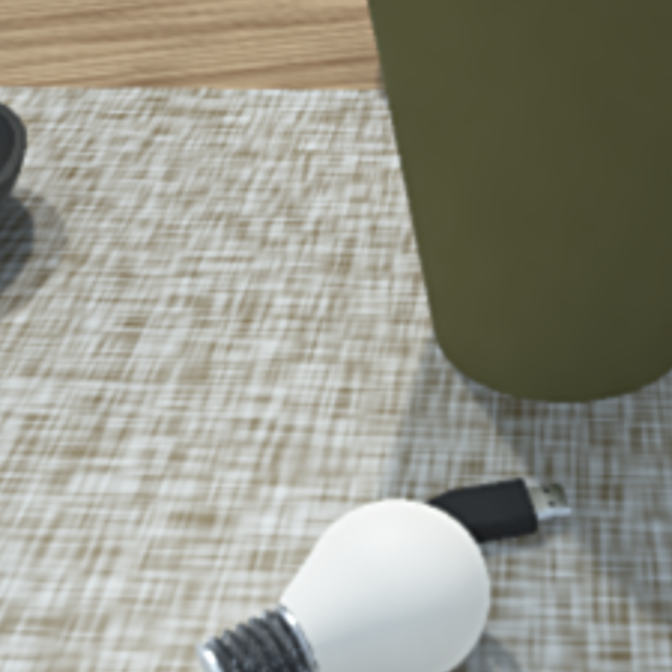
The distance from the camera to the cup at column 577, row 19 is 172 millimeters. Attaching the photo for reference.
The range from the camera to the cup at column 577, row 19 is 172 millimeters.
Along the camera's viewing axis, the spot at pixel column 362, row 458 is 219 millimeters out.
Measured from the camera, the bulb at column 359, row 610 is 155 millimeters away.
